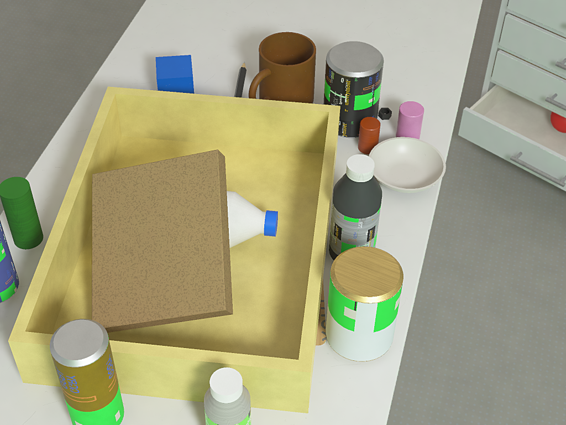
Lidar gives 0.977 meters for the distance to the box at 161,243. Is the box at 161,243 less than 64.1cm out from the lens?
No.

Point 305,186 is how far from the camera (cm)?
The depth is 115cm.

